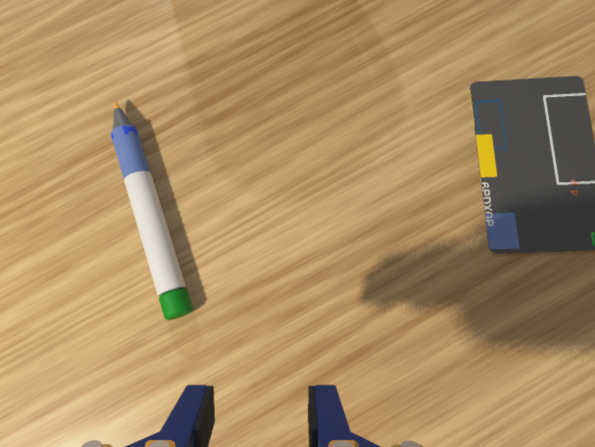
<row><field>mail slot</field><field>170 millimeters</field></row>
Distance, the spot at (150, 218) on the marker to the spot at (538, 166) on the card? 182 millimeters
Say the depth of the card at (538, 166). 235 millimeters
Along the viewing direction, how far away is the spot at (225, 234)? 238 millimeters
